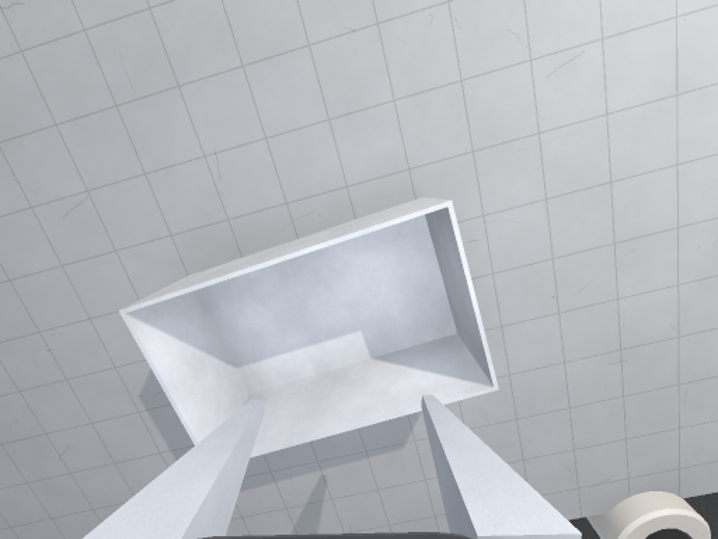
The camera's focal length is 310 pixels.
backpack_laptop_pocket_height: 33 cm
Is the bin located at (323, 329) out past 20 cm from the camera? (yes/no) yes
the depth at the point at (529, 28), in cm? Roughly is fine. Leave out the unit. 20
